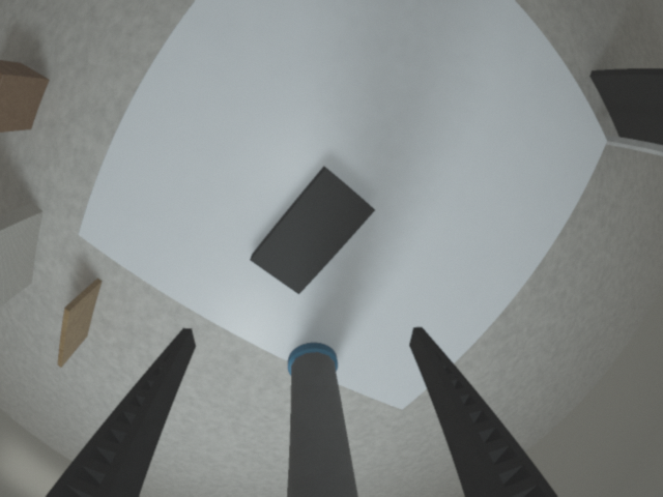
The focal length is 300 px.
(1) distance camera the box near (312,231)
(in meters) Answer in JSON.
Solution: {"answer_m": 0.395}
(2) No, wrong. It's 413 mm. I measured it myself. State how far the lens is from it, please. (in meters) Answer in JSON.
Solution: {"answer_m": 0.413}
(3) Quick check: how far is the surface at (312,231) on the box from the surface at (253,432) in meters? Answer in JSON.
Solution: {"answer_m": 2.142}
